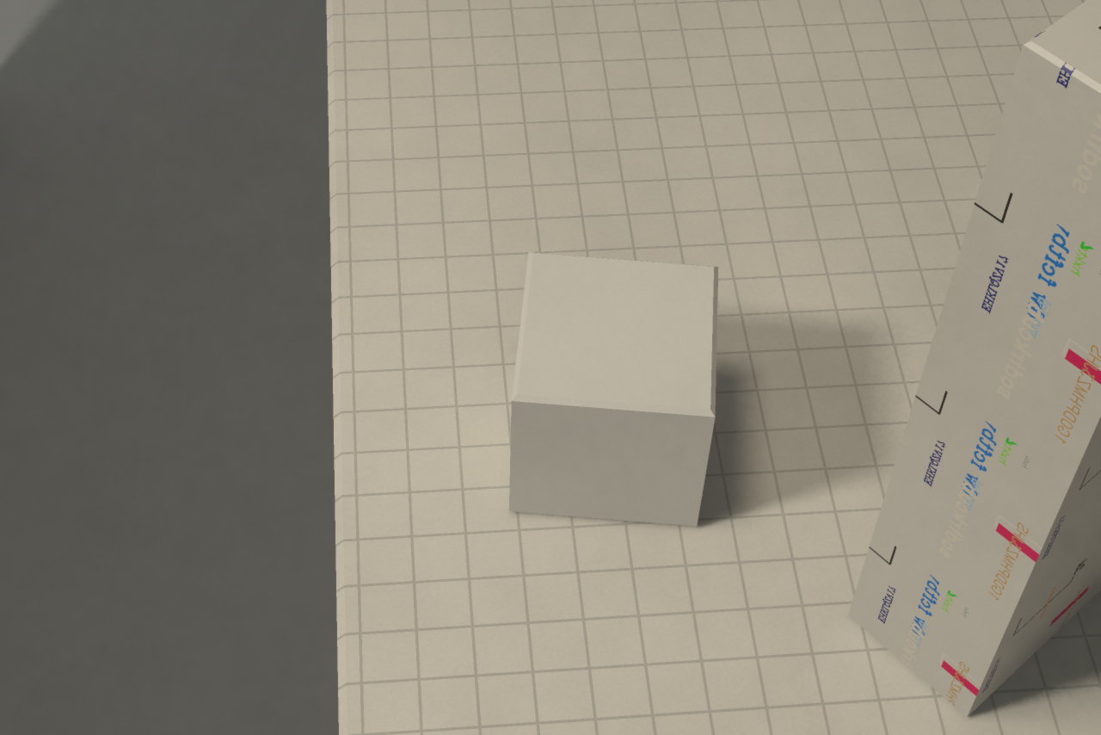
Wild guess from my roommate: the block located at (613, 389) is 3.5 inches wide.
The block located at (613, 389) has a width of 1.8 inches.
